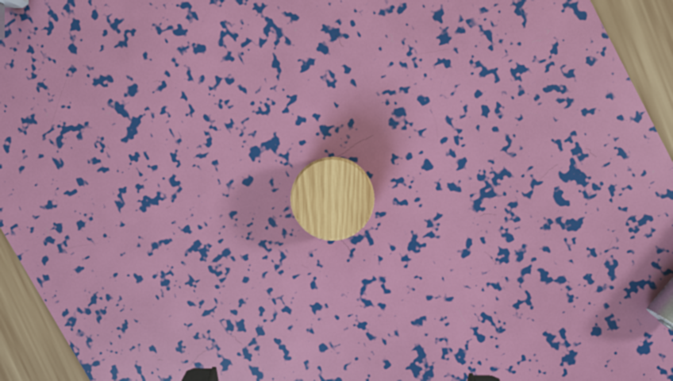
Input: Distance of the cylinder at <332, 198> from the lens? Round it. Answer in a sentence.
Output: The range from the camera to the cylinder at <332, 198> is 22cm.
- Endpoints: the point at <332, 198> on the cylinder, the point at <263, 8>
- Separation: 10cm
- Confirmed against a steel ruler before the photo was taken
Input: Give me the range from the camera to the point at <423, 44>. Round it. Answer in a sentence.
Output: The range from the camera to the point at <423, 44> is 23cm.
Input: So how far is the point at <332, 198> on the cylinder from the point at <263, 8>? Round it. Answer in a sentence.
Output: Taking depth into account, the point at <332, 198> on the cylinder and the point at <263, 8> are 10cm apart.
